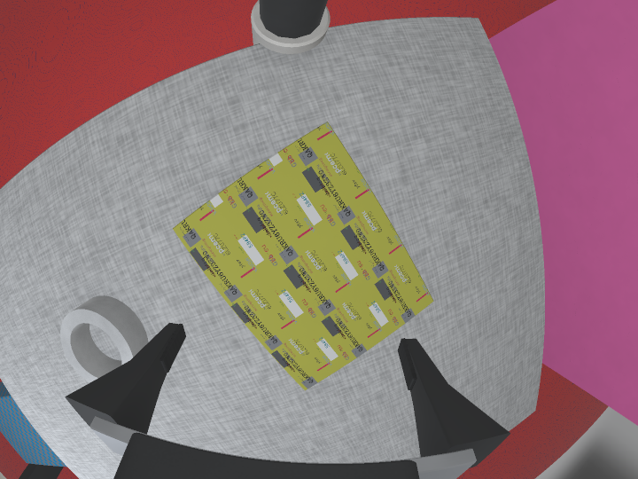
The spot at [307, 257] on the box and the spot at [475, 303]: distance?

0.28 meters

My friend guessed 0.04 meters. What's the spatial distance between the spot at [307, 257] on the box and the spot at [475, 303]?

0.28 meters

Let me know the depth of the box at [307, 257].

0.242 meters

